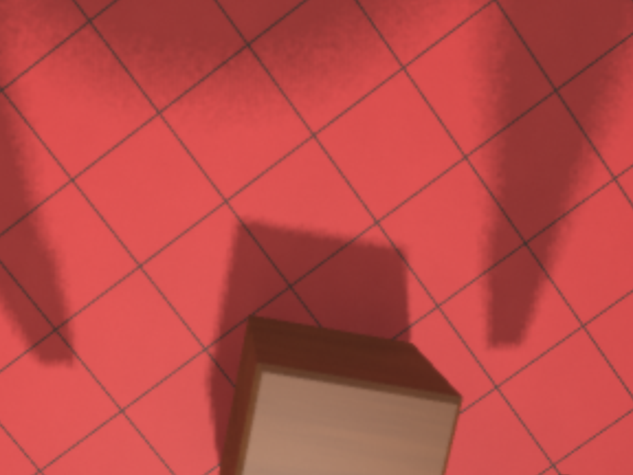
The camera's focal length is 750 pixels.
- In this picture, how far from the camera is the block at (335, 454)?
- 3.9 inches
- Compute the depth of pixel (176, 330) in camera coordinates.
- 4.8 inches
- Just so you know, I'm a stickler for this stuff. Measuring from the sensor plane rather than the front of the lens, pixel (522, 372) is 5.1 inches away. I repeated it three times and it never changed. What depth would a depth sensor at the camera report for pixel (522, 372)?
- 5.1 inches
